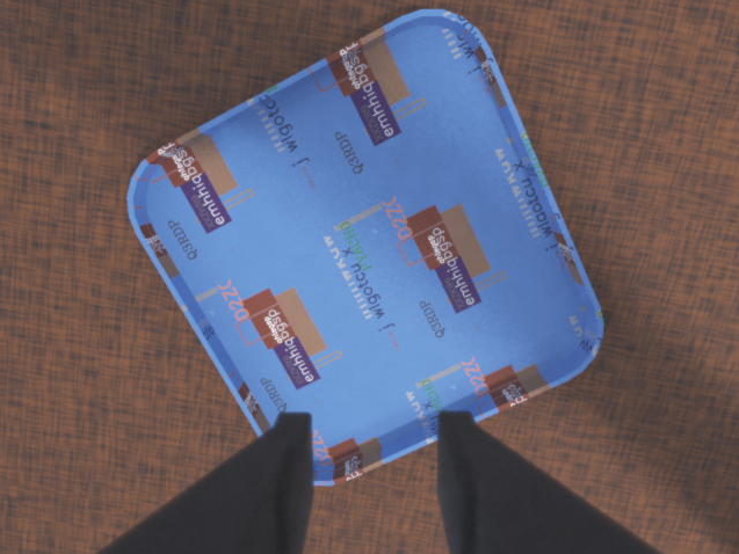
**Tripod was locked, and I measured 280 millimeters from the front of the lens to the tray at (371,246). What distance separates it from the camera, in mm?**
280 millimeters

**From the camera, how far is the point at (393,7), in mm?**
257 millimeters

